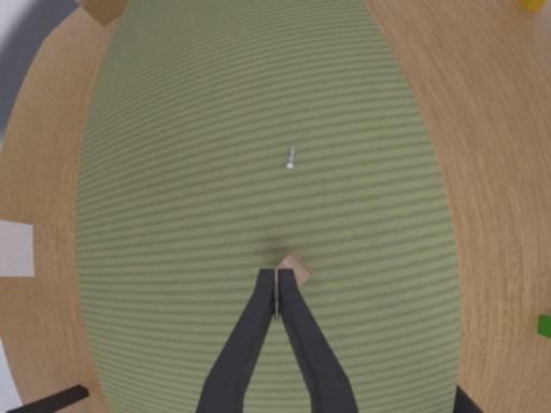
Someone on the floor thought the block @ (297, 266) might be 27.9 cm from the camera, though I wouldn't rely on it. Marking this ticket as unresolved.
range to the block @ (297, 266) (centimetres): 24.8
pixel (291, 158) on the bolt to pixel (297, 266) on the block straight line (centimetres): 13.1
